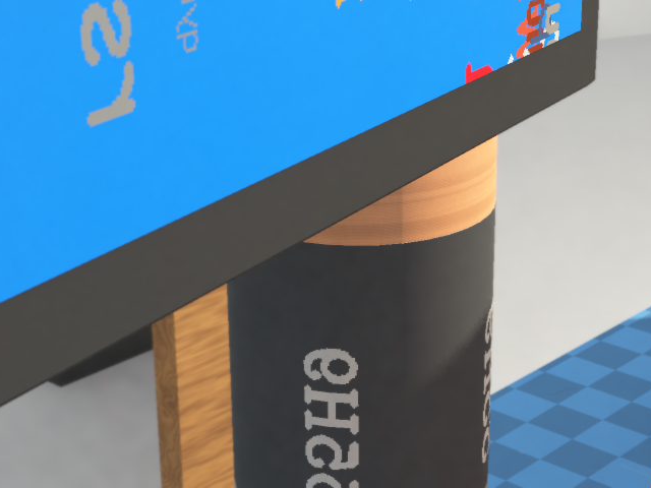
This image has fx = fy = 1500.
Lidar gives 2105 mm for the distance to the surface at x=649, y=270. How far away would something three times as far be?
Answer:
6315 mm
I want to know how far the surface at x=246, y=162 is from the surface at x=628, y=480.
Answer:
220 mm
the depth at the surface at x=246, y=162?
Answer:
151 mm
